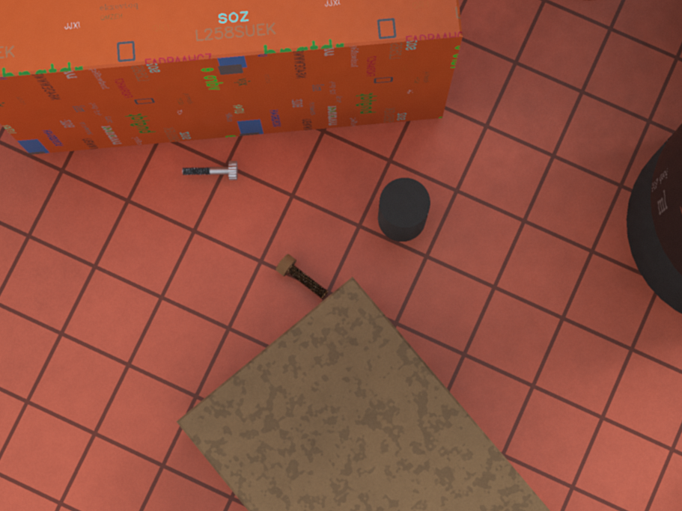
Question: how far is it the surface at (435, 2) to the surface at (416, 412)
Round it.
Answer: Between the surface at (435, 2) and the surface at (416, 412), the distance is 13 centimetres.

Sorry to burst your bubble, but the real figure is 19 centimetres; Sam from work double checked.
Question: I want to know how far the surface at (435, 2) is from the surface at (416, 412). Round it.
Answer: The direct distance between the surface at (435, 2) and the surface at (416, 412) works out to 19 centimetres.

